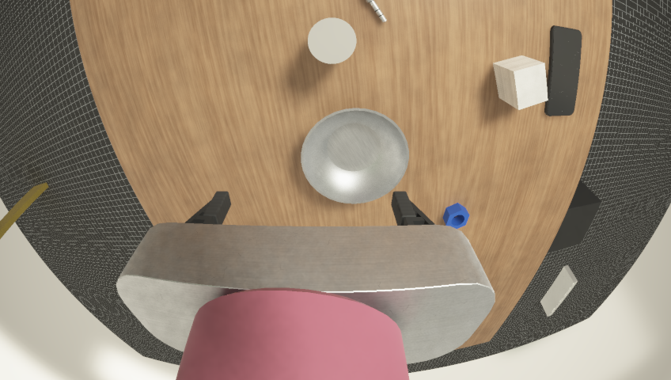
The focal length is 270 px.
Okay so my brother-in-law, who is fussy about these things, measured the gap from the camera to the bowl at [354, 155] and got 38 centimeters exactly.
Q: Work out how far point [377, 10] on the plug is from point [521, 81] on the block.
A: 19.3 centimeters.
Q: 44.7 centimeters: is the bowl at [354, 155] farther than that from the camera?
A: No.
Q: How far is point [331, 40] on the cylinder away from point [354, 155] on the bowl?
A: 17.4 centimeters.
